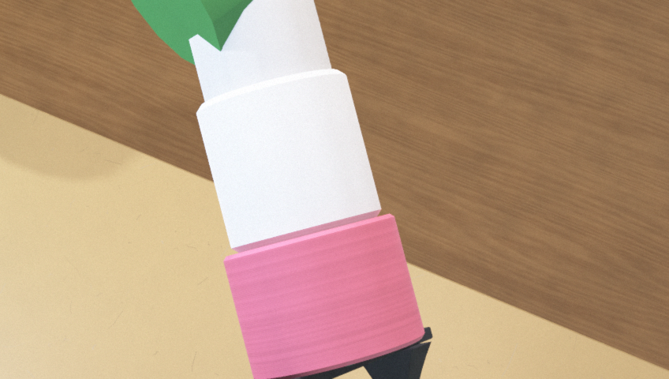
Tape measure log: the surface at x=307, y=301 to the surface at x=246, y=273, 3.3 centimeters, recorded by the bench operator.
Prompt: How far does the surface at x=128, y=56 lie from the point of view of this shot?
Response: Roughly 185.7 centimeters.

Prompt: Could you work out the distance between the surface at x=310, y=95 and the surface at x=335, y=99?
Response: Roughly 1.5 centimeters.

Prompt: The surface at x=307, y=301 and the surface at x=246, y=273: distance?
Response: 3.3 centimeters.

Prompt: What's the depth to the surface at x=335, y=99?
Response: Roughly 59 centimeters.

